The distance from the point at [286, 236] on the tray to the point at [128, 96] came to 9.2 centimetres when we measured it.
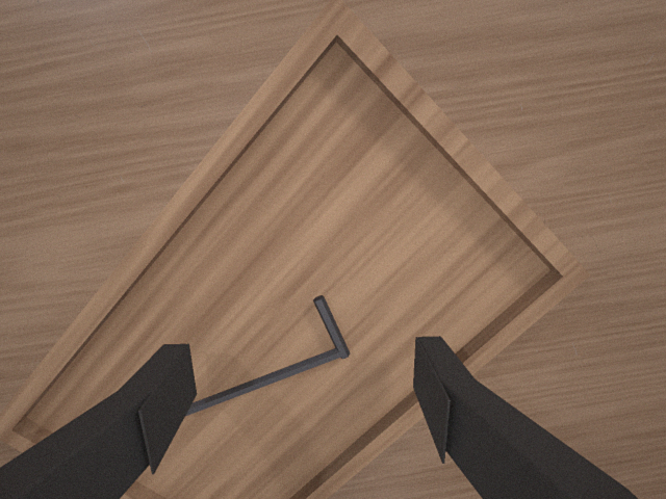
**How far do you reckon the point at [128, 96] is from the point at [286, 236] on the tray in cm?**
9.2 centimetres

